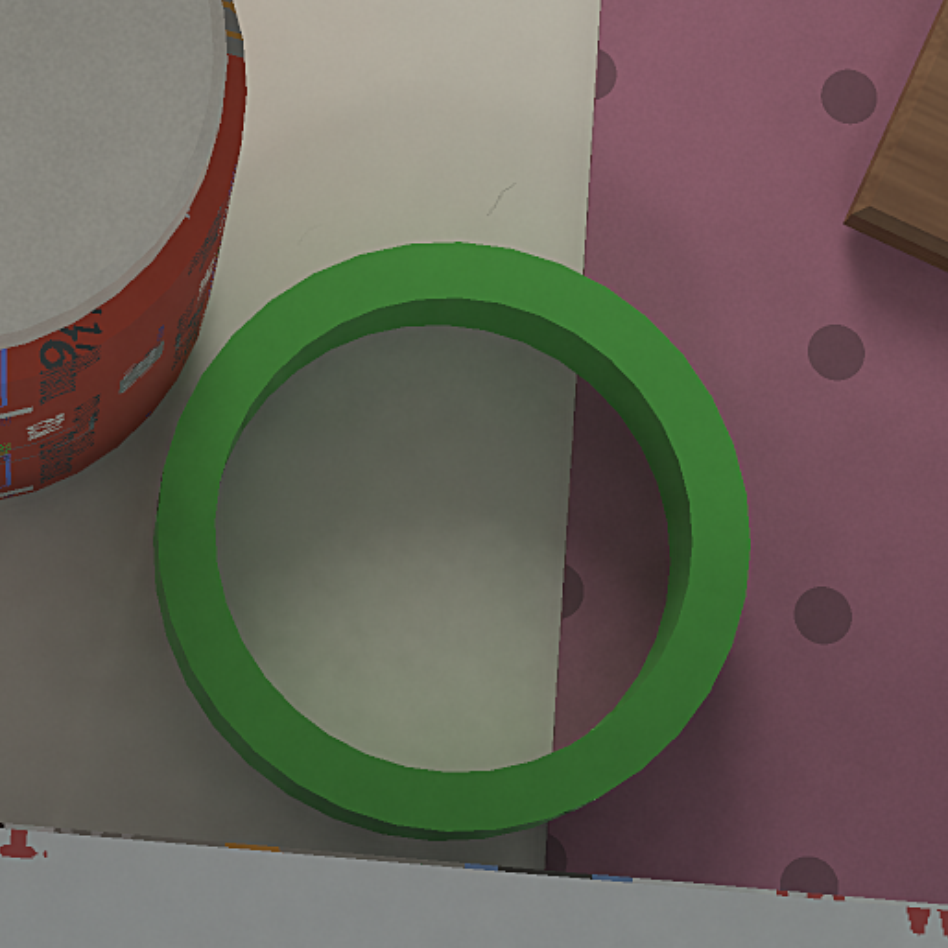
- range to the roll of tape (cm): 67.2
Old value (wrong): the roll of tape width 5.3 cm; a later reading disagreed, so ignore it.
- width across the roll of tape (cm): 9.6
